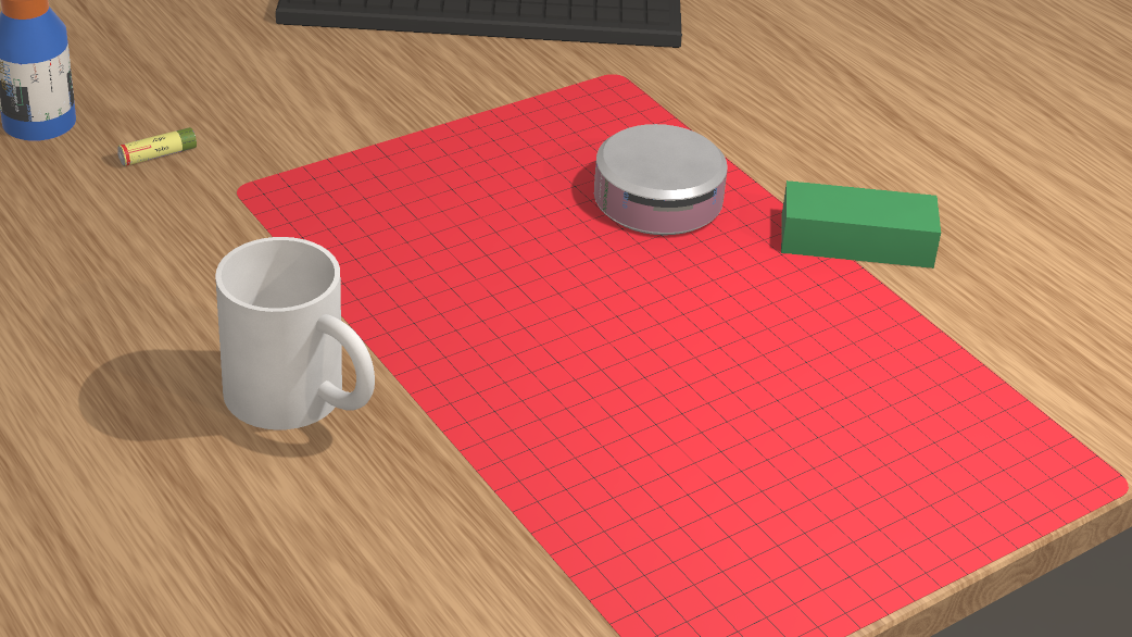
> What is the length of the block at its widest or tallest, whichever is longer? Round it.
10 cm
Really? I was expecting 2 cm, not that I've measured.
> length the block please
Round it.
10 cm
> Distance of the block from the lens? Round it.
119 cm
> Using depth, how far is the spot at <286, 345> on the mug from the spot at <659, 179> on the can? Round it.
30 cm
